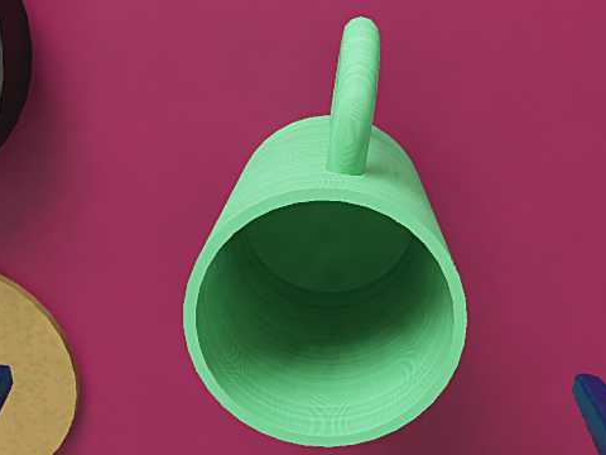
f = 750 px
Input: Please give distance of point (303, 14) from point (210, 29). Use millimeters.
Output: 33
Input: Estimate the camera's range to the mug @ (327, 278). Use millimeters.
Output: 283
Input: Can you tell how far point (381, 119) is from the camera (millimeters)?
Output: 268
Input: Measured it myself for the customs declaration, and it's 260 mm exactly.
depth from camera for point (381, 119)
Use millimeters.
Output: 260
